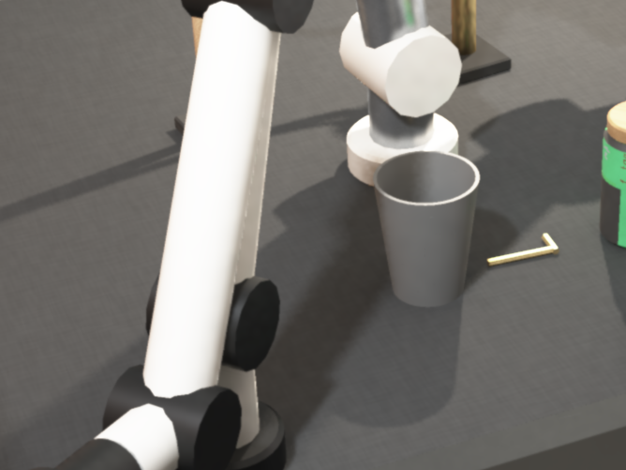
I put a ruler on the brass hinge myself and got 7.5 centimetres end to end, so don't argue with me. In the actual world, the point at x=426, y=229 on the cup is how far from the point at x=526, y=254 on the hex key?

approximately 14.3 centimetres

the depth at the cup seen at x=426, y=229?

approximately 140.1 centimetres

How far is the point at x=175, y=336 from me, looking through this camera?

approximately 115.5 centimetres

